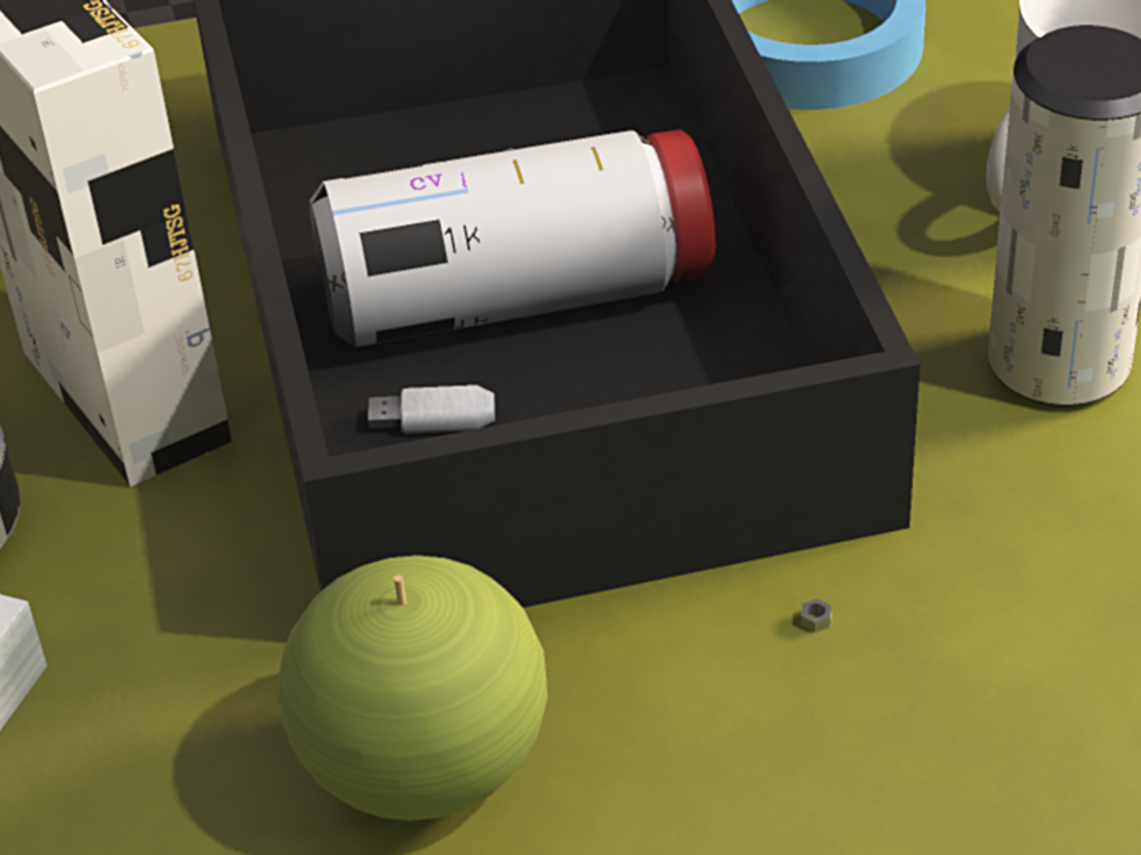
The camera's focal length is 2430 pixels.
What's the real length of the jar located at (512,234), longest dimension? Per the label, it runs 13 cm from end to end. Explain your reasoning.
True span = 13.0 cm (from the question)
No estimate is needed, so the answer is 13.0 cm.
